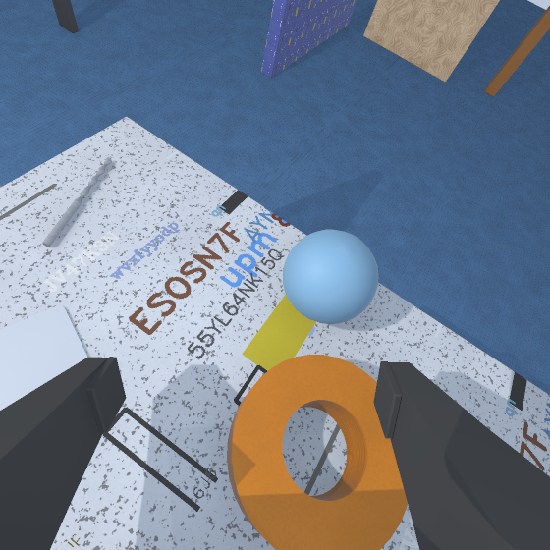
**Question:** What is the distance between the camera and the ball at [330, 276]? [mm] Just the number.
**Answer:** 130

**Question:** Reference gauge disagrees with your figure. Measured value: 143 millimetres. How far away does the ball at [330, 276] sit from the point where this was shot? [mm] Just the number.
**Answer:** 143

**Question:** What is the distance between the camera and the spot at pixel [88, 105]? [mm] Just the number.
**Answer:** 1326

